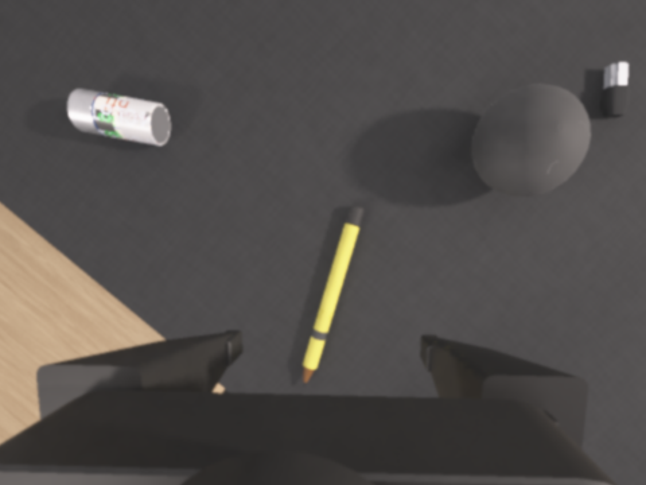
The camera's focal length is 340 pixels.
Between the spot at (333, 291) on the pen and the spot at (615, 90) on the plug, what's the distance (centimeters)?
24.1 cm.
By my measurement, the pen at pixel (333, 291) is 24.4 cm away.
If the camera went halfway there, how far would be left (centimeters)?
12.2 cm.
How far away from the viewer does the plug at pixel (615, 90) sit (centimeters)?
22.7 cm.
